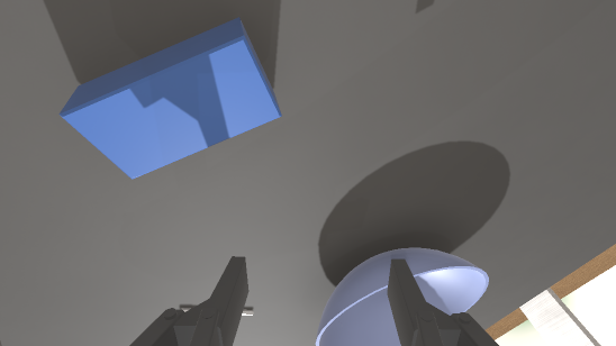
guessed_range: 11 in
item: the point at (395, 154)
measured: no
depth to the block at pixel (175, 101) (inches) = 4.5
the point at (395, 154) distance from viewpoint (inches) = 7.6
